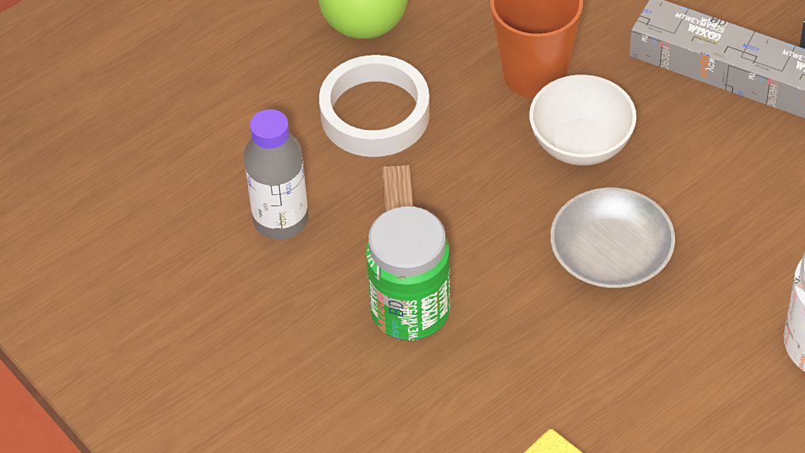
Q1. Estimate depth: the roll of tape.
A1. ~1.96 m

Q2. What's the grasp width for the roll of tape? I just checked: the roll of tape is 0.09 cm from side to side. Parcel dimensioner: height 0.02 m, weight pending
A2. It looks closer to 0.09 m, so I'd double-check that 0.09 cm.

